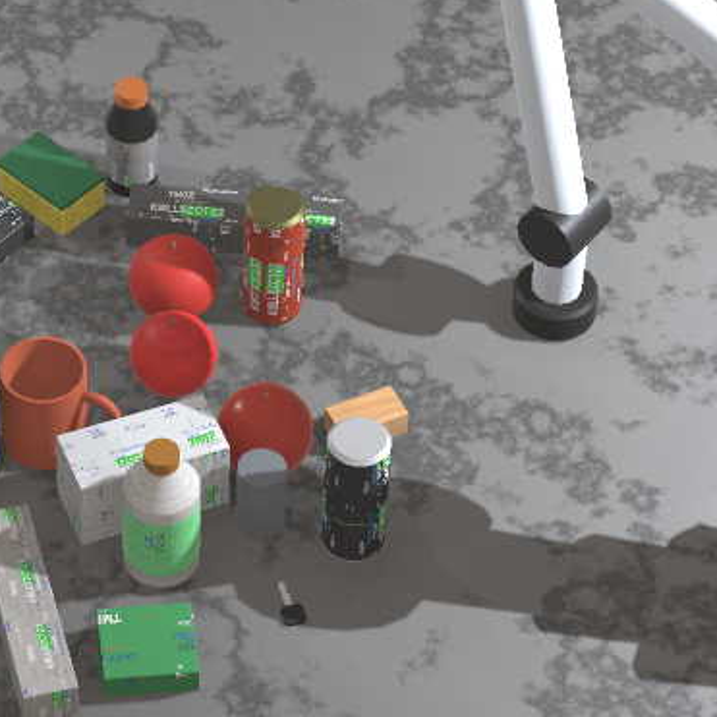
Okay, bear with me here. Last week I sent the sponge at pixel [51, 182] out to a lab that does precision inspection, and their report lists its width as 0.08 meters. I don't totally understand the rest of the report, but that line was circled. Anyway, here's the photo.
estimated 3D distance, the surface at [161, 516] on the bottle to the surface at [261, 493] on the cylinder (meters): 0.13
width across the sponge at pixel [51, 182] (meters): 0.08
